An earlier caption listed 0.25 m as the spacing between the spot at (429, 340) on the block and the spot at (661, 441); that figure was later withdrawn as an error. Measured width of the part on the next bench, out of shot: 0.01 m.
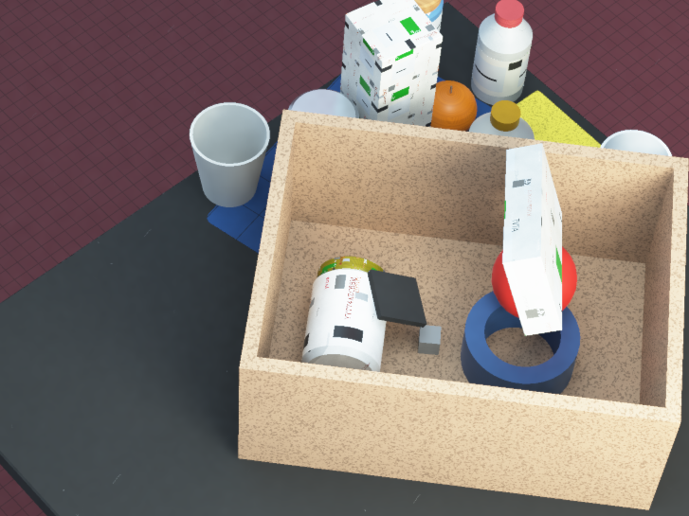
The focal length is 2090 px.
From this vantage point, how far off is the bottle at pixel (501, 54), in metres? Measured from the camera, the bottle at pixel (501, 54) is 2.21 m away.
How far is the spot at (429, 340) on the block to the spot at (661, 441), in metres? Straight-line distance, the spot at (429, 340) on the block to the spot at (661, 441): 0.28 m.
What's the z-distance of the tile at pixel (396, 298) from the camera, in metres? The camera is separated from the tile at pixel (396, 298) by 2.05 m.
